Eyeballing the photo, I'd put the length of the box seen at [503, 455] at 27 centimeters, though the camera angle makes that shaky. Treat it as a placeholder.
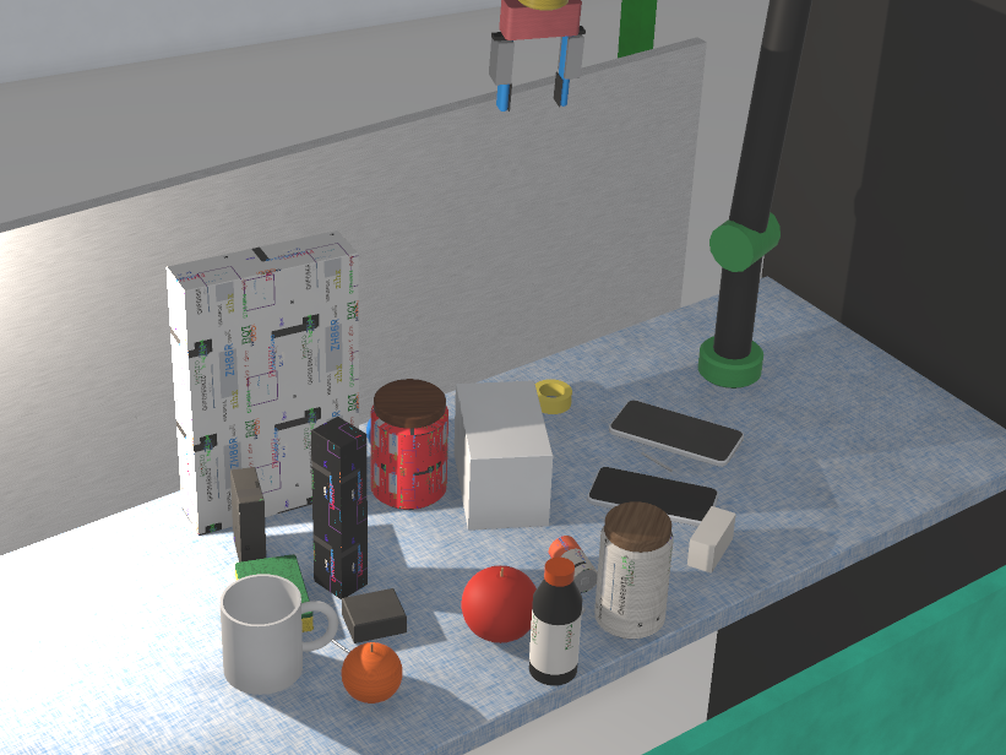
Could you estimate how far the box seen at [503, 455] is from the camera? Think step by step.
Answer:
Actual size ≈ 17.4 cm
Opposite edges: (499, 383), (507, 527)
Size in pixels = √((507 − 499)² + (527 − 383)²) = 144 px
Focal length ≈ 1920 px
Distance from the camera = focal length × actual size ÷ size in pixels = 1920 × 17.4 ÷ 144 = 232.0 cm
